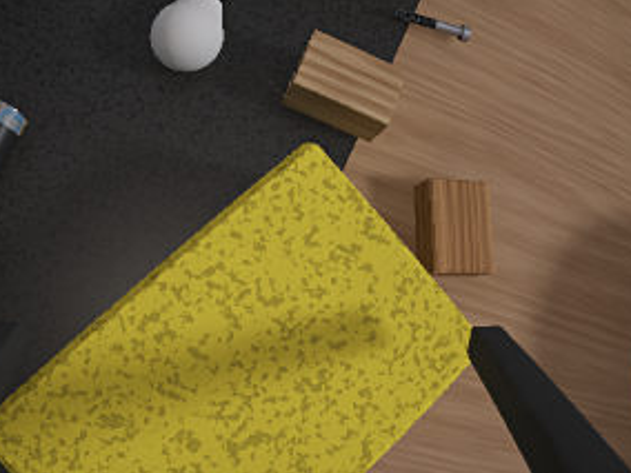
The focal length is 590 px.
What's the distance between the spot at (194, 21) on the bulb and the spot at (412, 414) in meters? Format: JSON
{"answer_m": 0.12}
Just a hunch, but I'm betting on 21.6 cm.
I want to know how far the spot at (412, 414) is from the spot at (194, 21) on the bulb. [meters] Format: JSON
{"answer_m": 0.12}
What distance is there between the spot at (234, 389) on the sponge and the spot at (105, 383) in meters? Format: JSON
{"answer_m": 0.029}
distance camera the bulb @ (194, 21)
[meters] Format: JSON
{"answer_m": 0.156}
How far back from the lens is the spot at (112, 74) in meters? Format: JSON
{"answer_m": 0.17}
